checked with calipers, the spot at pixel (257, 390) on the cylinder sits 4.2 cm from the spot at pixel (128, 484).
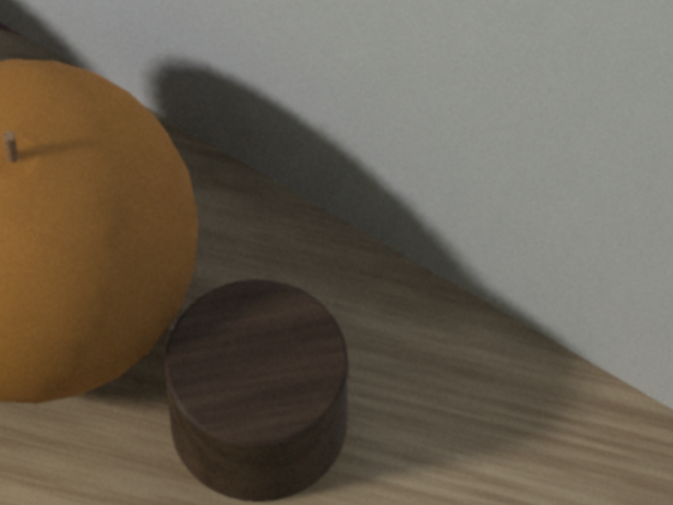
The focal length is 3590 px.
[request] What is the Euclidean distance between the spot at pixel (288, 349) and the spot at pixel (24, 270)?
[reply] 5.8 cm.
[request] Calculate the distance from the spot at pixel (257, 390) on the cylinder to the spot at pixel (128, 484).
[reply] 4.2 cm.
